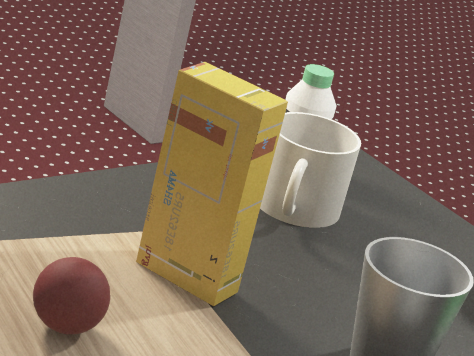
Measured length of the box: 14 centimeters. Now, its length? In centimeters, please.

14 centimeters.

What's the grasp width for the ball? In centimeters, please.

4 centimeters.

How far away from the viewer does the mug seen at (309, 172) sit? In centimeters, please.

93 centimeters.

